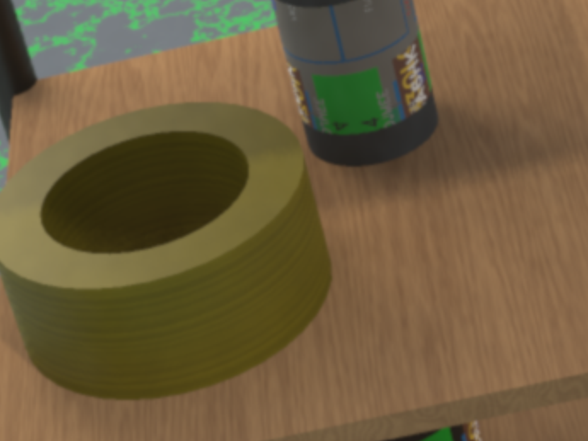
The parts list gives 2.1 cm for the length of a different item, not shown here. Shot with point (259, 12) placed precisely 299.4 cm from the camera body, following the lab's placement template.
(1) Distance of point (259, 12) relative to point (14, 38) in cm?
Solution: About 213 cm
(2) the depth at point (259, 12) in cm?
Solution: 299.4 cm
